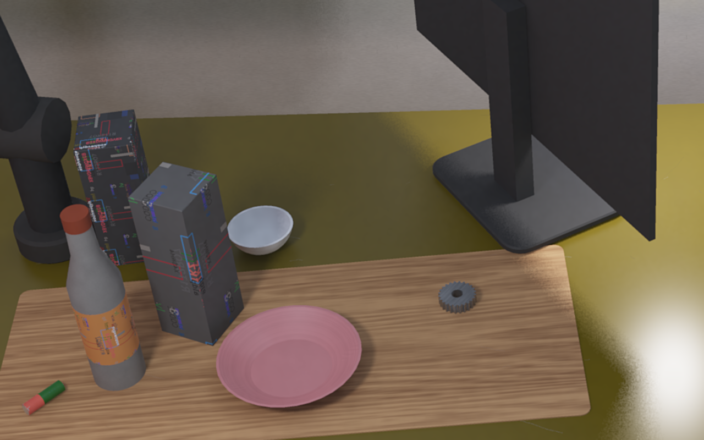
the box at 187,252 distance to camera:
1.65 metres
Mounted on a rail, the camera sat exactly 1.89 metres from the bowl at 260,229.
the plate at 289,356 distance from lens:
1.7 metres
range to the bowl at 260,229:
1.89 metres
